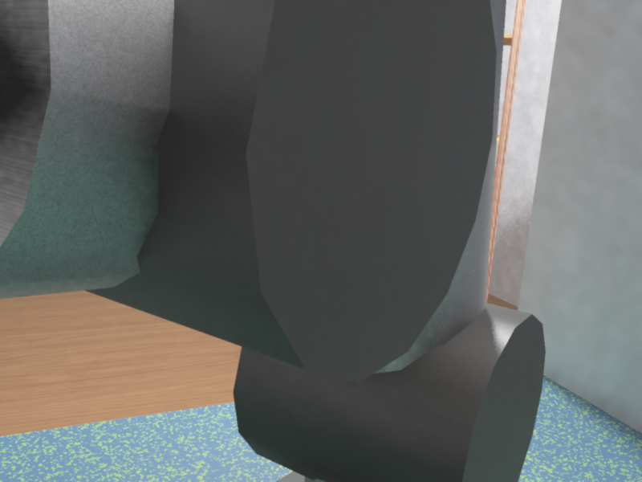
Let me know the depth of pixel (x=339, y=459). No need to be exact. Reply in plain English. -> Roughly 0.27 metres from the viewpoint.
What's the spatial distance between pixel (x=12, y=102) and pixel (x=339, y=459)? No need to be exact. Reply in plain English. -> Approximately 0.22 metres.
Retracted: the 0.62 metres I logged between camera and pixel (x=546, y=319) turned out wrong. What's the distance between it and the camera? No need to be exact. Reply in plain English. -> Pixel (x=546, y=319) sits about 0.6 metres away.
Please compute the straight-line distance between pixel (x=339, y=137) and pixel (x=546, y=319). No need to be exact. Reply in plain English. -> They're about 0.53 metres apart.
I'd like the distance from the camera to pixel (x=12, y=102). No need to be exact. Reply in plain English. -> Close to 0.09 metres.
